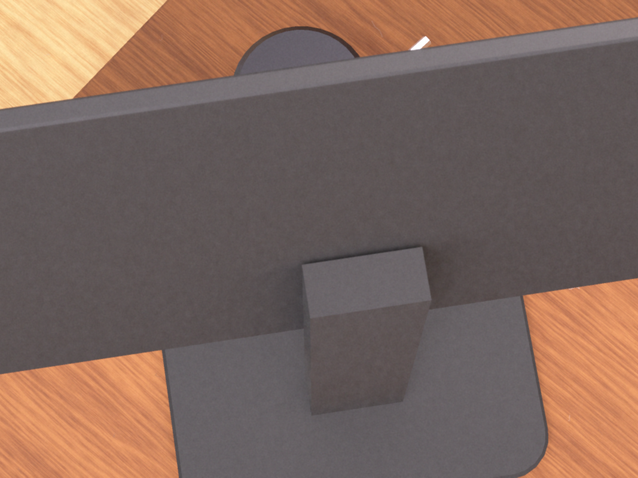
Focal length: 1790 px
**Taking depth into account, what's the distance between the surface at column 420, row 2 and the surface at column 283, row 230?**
42.3 centimetres

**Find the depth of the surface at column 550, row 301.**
109 centimetres

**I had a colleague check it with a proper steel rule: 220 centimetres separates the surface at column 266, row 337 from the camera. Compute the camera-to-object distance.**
220 centimetres

